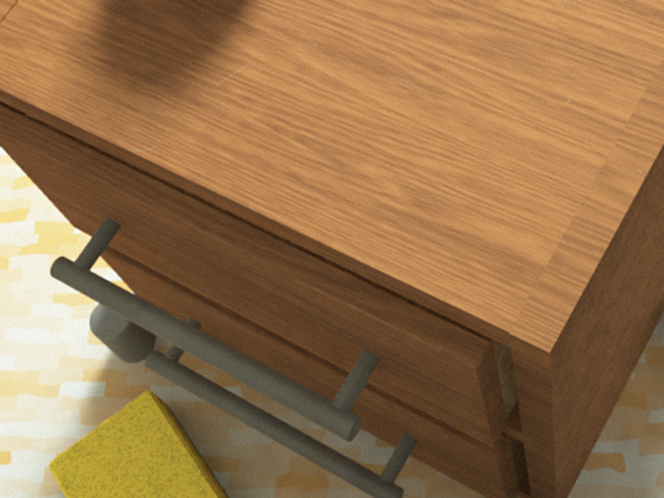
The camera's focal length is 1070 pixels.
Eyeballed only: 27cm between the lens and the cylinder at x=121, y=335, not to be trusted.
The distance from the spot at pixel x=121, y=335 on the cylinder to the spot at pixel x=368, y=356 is 24.4cm.
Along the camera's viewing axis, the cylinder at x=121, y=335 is 63.2cm out.
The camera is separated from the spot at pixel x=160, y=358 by 58.4cm.
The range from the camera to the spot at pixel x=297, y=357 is 52.6cm.
